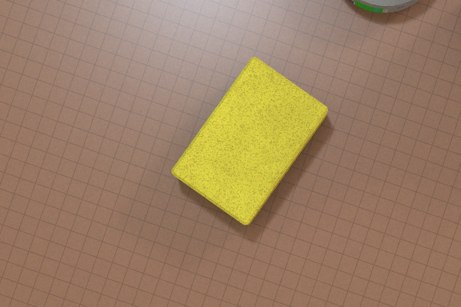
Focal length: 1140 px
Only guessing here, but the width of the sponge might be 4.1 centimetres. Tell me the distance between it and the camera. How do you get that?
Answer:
Real size ≈ 6.9 cm
Opposite edges: (211, 113), (289, 168)
Apparent size = sqrt((289 - 211)^2 + (168 - 113)^2) = 95 px
Distance from the camera = focal length * real size / apparent size = 1140 * 6.9 / 95 = 82.8 cm
